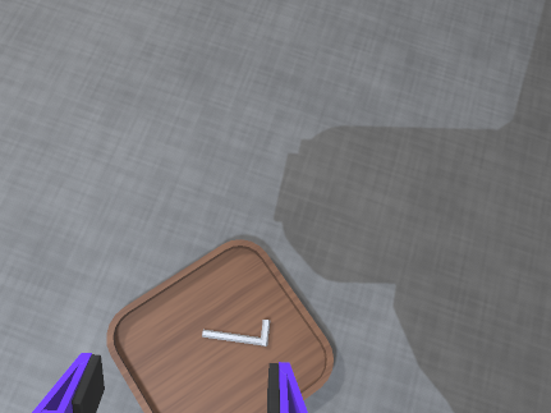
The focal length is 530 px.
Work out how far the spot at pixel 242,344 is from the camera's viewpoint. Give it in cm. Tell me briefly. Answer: The spot at pixel 242,344 sits about 34.5 cm away.
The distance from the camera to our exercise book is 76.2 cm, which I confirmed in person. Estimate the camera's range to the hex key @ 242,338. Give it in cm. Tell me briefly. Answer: About 34.2 cm from the camera.
